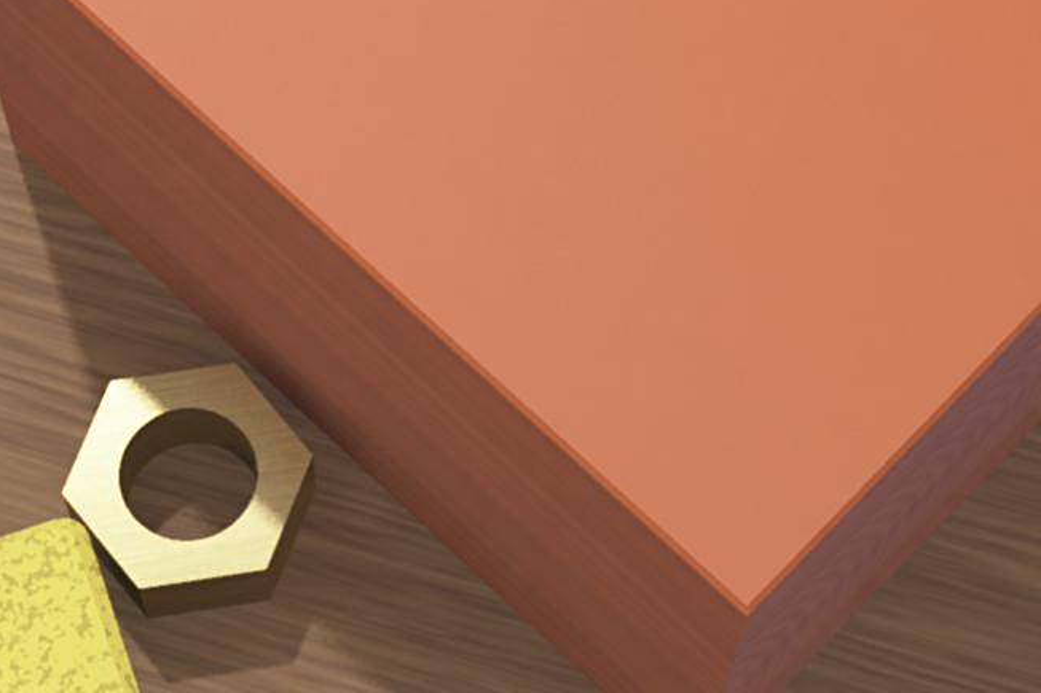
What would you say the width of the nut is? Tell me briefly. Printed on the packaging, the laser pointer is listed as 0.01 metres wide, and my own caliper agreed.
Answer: Measured across, the nut comes to 0.036 metres.
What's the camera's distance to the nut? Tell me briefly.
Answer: The camera sees the nut at a depth of 0.538 metres.
